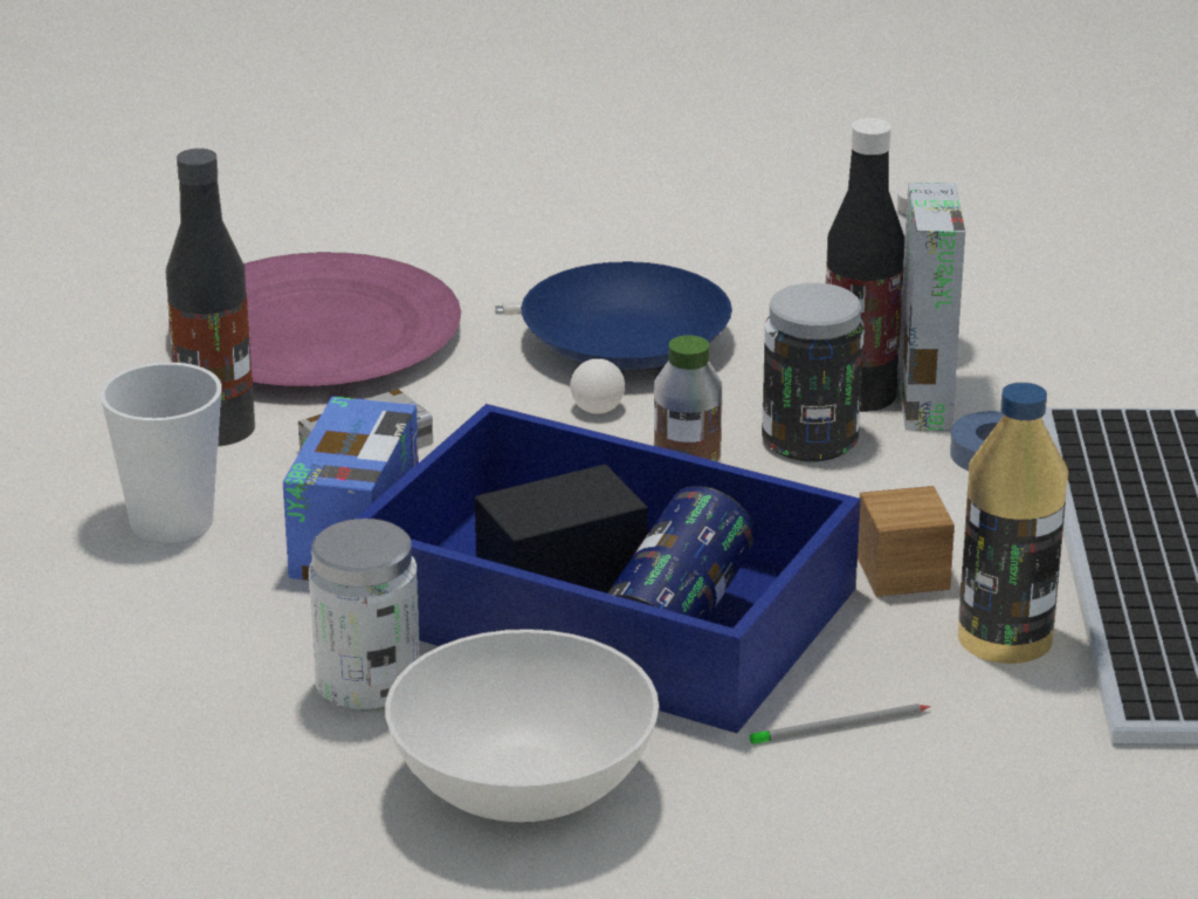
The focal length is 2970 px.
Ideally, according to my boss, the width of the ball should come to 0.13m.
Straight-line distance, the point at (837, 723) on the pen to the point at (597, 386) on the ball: 0.45m.
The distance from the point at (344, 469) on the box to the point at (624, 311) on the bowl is 0.45m.
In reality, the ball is 0.04m wide.
